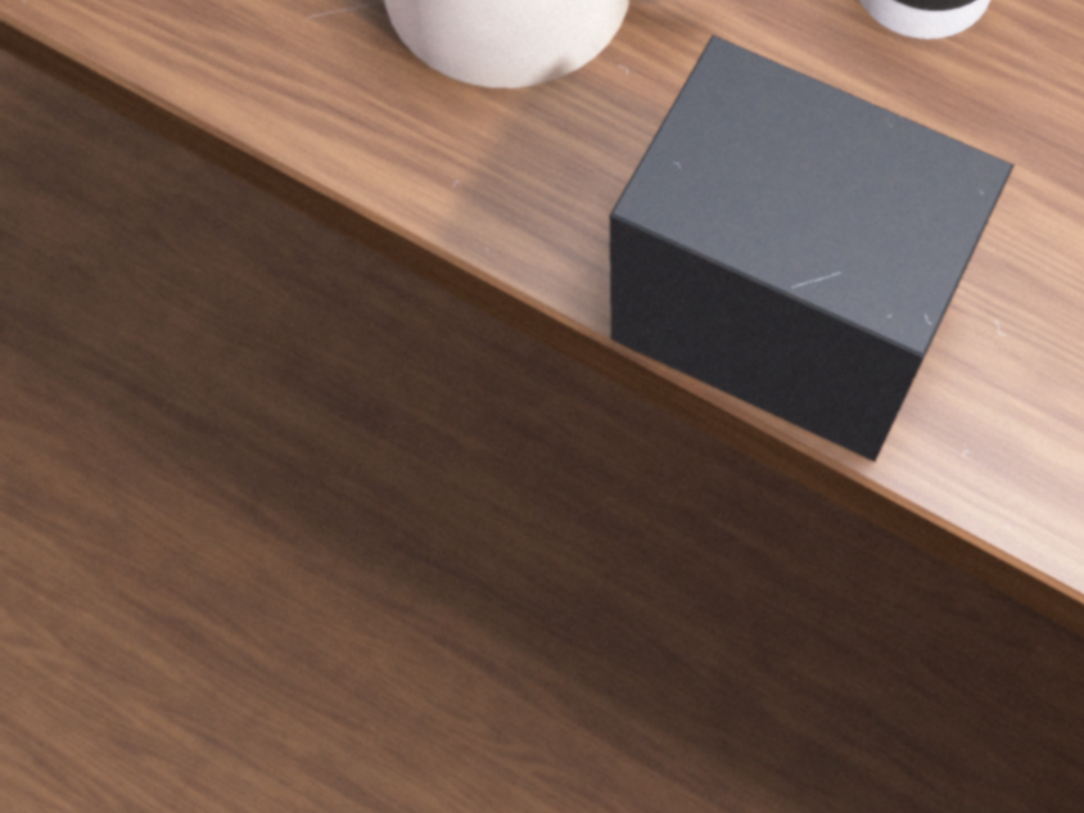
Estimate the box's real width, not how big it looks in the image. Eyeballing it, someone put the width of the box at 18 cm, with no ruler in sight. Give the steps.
Distance: about 40.4 cm
Edge pixels: (636, 169), (944, 313)
Span in the image = sqrt((944 - 636)^2 + (313 - 169)^2) = 340 px
Focal length: about 1590 px
True span = distance * span in the image / focal length = 40.4 * 340 / 1590 = 8.6 cm
